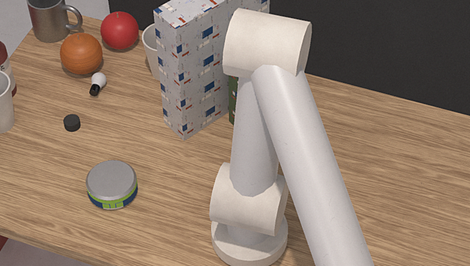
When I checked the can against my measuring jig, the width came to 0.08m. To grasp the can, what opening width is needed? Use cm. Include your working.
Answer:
True size = 8.0 cm (from the question)
There's nothing to calculate: the width is 8.0 cm.
